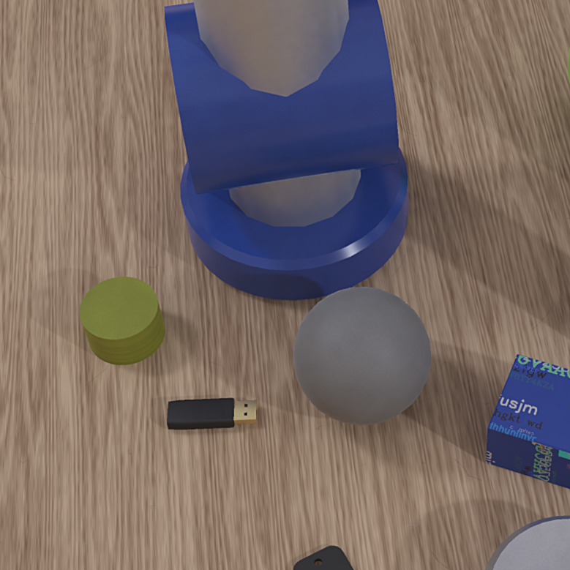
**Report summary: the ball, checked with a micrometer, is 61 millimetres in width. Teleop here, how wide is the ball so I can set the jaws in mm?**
61 millimetres

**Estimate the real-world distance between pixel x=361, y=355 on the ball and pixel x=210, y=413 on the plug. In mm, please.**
88 millimetres

